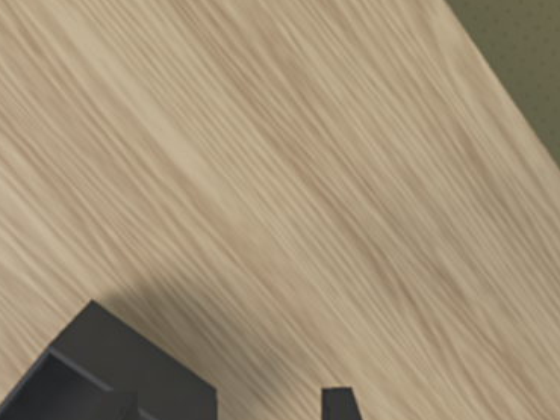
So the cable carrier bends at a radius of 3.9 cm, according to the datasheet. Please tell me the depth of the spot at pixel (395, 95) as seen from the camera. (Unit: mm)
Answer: The spot at pixel (395, 95) sits about 283 mm away.
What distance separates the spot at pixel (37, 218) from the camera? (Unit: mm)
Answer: 260 mm, roughly.
